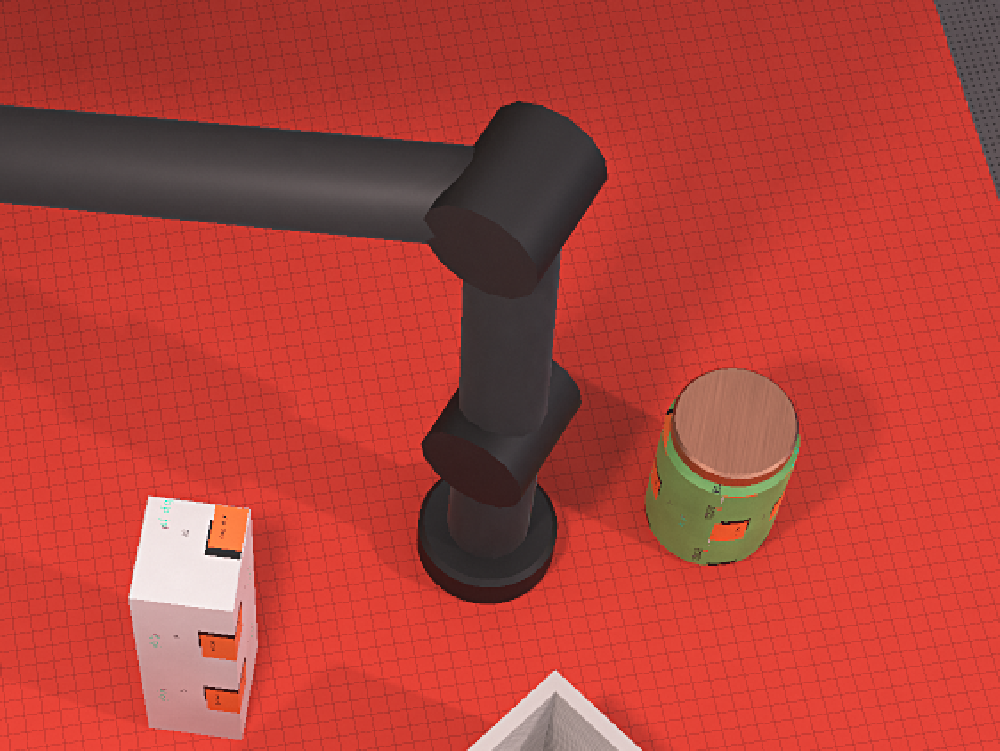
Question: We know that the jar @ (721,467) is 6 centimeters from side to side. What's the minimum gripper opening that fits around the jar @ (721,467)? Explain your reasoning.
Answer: Actual size ≈ 6.0 cm (your figure)
So the width is 6.0 cm.
